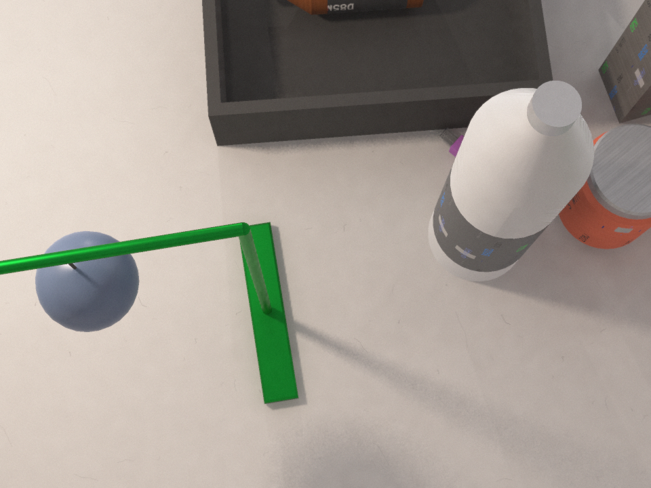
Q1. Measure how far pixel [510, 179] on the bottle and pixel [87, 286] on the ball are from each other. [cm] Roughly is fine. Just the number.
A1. 28

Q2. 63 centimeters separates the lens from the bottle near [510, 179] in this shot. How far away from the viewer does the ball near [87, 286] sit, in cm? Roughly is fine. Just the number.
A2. 60

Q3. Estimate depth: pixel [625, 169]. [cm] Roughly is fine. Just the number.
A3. 78

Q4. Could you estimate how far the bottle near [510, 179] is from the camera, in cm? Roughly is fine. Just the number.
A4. 63

